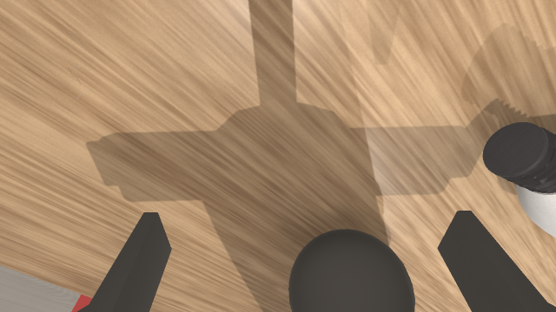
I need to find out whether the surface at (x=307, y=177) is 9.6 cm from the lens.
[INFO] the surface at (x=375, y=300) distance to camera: 13.5 cm
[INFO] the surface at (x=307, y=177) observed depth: 16.3 cm
